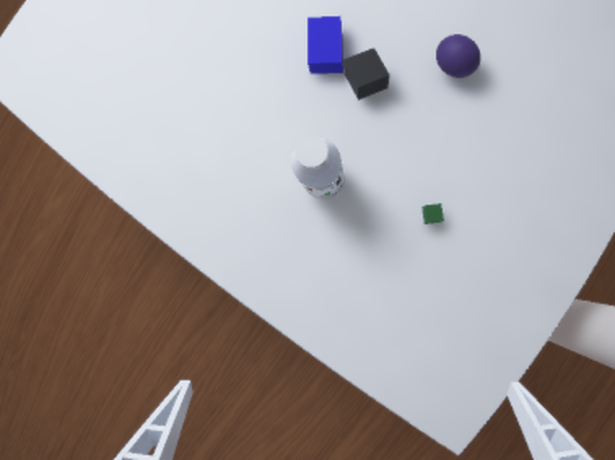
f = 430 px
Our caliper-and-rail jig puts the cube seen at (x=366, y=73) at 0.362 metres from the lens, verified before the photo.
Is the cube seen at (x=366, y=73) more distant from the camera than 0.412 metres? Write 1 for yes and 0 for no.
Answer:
0
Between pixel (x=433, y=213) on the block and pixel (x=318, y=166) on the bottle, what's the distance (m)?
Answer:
0.125 metres
